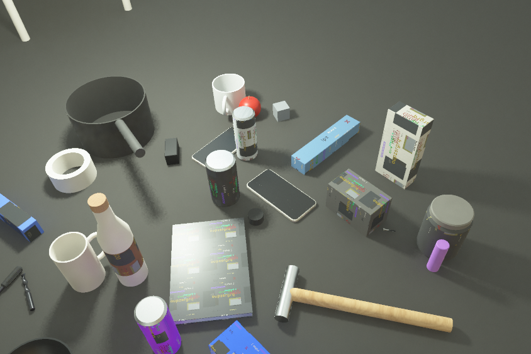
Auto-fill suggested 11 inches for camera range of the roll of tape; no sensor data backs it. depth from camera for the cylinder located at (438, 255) 32.9 inches
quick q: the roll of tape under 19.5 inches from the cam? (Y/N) N
